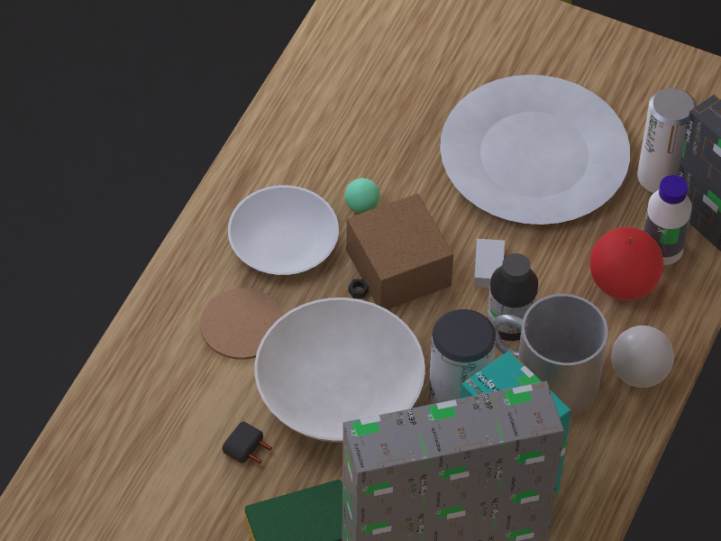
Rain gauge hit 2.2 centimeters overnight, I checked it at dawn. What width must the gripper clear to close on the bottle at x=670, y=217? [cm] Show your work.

Depth: about 269.5 cm
Endpoints: (646, 215), (687, 223)
Size in the image = sqrt((687 - 646)^2 + (223 - 215)^2) = 42 px
Focal length: about 2460 px
Physical size = depth * size in the image / focal length = 269.5 * 42 / 2460 = 4.6 cm
